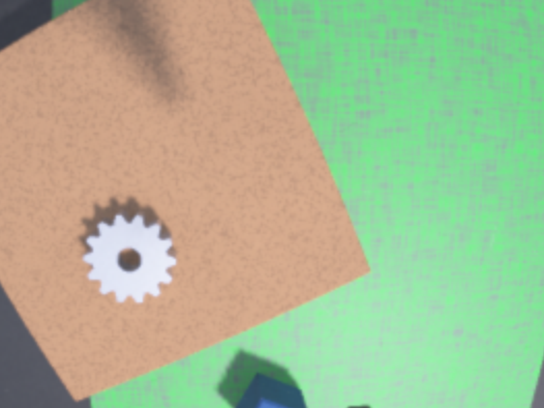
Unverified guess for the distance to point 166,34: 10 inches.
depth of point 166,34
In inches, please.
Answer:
8.5
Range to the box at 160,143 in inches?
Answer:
8.8
